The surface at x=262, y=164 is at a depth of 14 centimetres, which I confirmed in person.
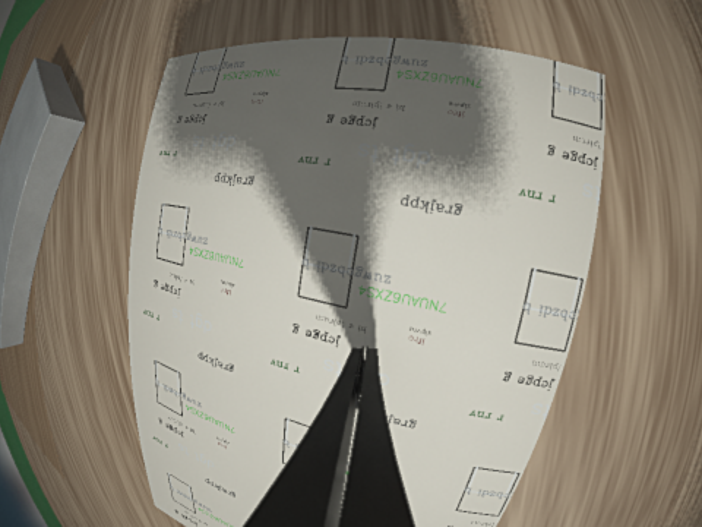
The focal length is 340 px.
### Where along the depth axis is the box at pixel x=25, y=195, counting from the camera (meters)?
0.173 m from the camera.

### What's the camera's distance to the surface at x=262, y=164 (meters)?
0.14 m from the camera.

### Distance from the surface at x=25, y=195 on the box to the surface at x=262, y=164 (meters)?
Straight line: 0.213 m.

